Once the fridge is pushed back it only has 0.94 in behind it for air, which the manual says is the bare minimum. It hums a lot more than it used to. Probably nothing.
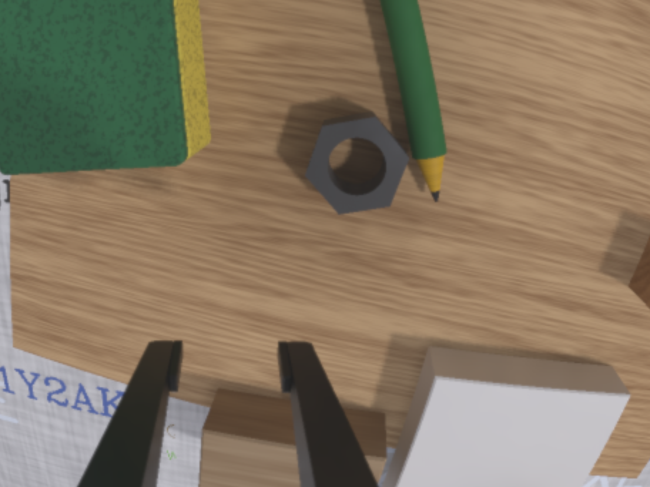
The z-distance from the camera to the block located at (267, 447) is 8.4 in.
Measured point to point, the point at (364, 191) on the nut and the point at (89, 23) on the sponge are 4.4 in apart.
